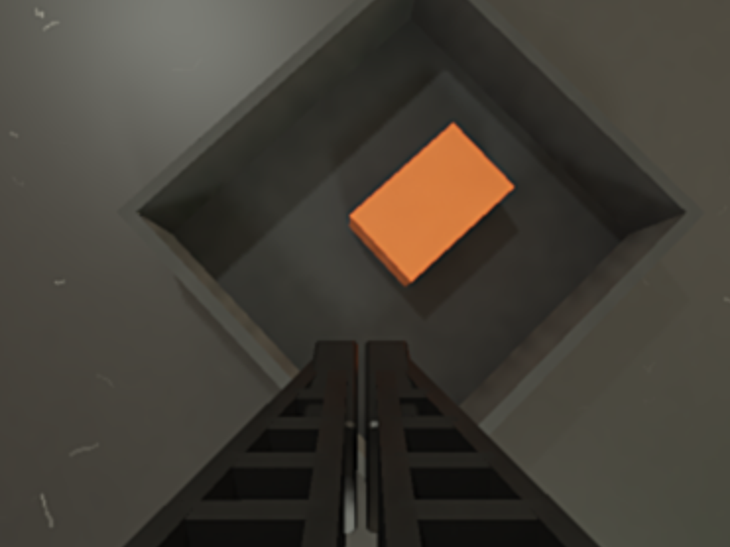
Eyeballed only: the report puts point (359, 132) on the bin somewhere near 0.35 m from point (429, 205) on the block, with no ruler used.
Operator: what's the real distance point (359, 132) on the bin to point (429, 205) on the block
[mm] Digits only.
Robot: 50
